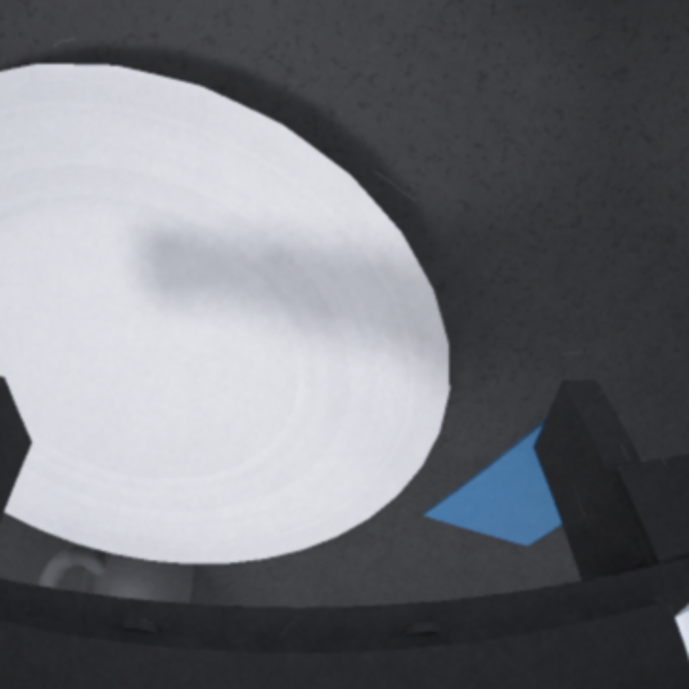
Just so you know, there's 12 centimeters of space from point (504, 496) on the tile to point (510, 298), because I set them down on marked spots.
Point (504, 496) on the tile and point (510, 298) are 12 centimeters apart.
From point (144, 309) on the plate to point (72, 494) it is 12 centimeters.
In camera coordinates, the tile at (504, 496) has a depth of 25 centimeters.
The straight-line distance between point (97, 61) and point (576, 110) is 13 centimeters.
